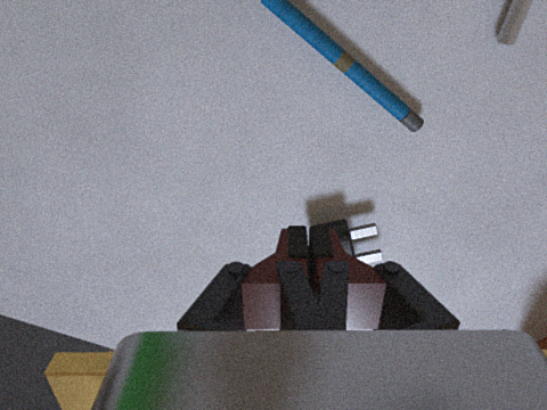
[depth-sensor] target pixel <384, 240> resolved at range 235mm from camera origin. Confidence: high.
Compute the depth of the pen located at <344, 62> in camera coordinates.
Depth: 174mm.
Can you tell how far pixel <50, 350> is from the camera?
That's 1584mm.
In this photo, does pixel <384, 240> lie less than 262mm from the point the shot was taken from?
Yes.
